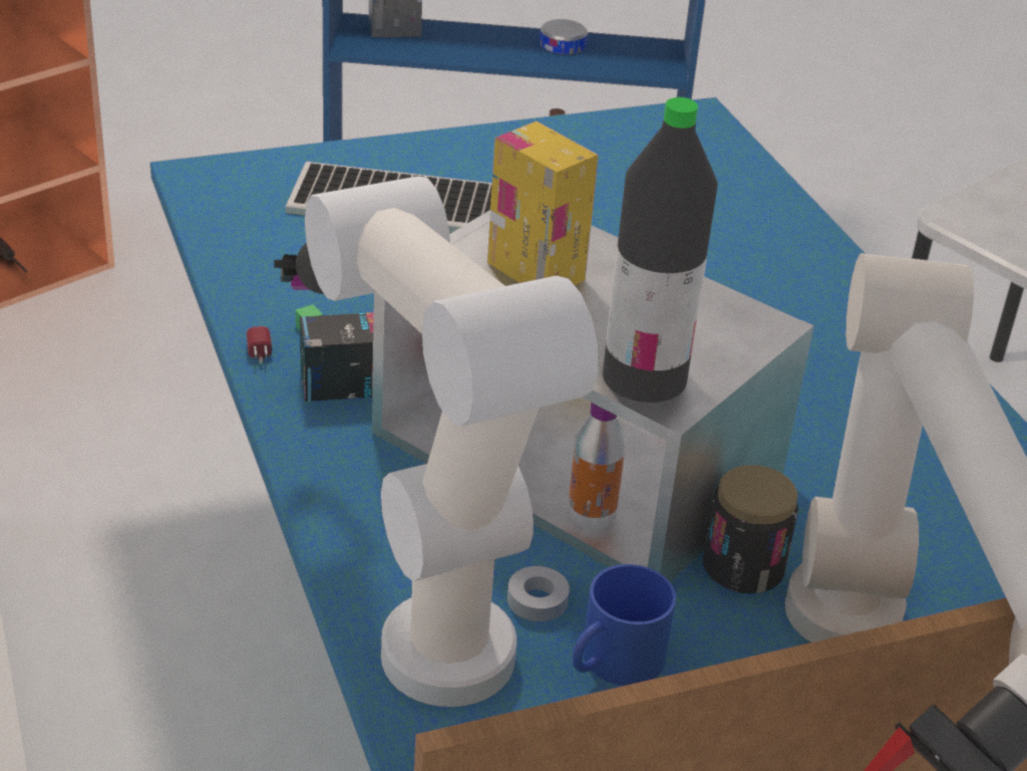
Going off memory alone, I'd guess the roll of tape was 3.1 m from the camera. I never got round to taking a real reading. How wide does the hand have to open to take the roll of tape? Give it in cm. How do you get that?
Distance ≈ 173.9 cm
Edge pixels: (507, 593), (568, 593)
Size in pixels = 568 - 507 = 61 px
Focal length ≈ 1670 px
Real size = distance · size in pixels / focal length = 173.9 · 61 / 1670 = 6.4 cm
